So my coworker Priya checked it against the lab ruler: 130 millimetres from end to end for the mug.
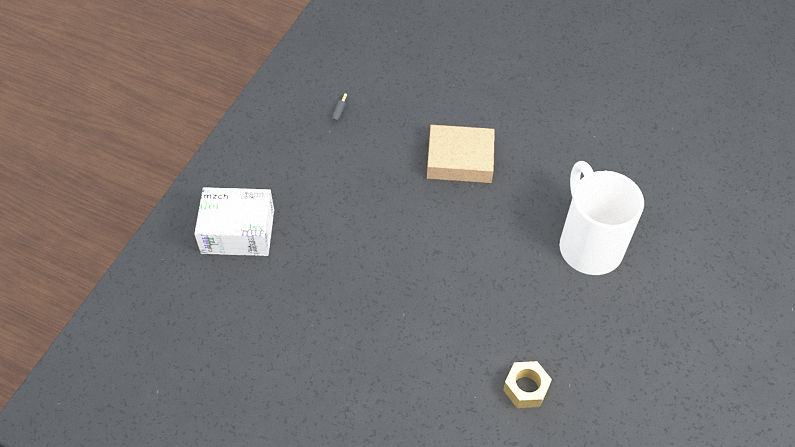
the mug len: 130 millimetres
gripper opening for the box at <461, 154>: 85 millimetres
